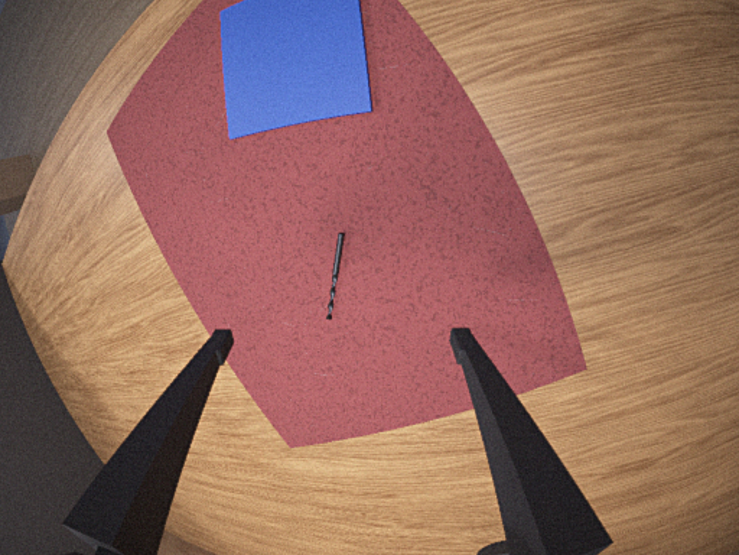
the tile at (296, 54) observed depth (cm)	17.9
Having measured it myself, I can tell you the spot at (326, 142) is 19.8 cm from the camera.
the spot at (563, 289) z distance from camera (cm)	18.4
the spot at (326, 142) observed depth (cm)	19.8
